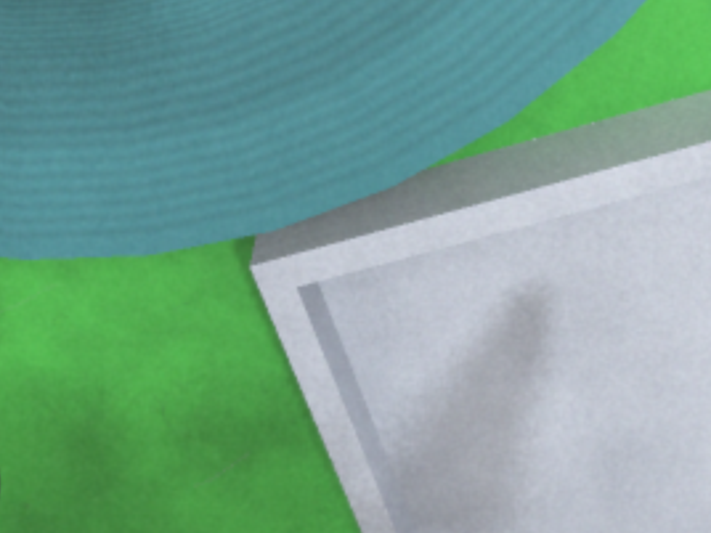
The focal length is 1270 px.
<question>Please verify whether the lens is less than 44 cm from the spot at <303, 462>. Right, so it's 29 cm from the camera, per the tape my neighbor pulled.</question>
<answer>yep</answer>
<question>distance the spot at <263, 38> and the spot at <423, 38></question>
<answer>2.8 cm</answer>
